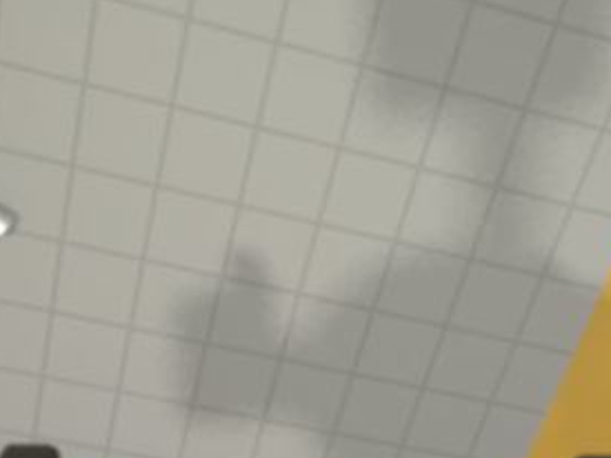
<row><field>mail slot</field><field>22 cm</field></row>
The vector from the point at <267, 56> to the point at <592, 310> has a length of 10.5 cm.
